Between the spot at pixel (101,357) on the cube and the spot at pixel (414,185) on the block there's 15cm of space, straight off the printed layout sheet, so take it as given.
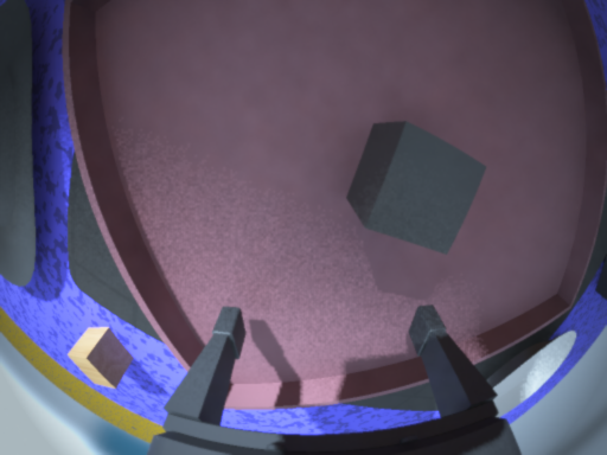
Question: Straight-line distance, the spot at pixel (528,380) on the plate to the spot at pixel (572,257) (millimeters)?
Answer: 149

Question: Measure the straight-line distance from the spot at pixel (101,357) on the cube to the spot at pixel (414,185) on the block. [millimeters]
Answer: 150

